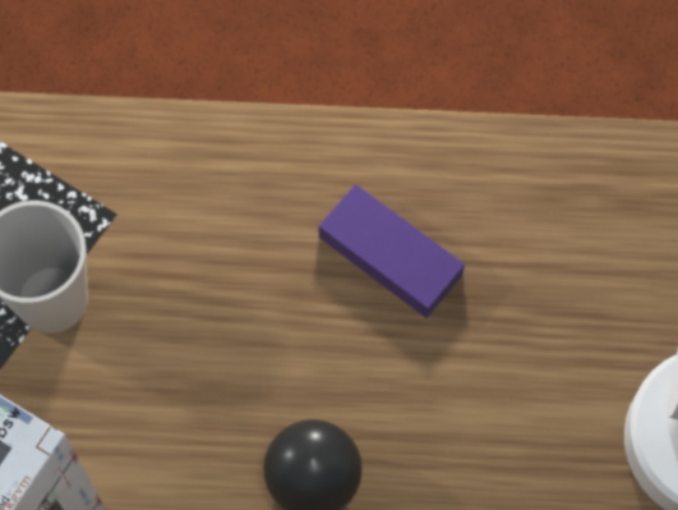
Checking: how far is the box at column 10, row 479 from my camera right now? 97.9 cm
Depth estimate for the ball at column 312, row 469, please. 110.8 cm
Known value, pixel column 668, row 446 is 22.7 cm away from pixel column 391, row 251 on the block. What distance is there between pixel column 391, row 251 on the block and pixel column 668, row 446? 22.7 cm
